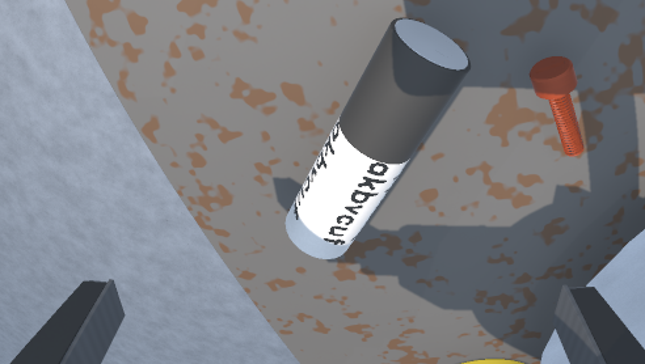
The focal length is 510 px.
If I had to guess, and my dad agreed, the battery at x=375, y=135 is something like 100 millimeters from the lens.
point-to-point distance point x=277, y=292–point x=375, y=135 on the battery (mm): 102
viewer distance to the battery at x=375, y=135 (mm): 118
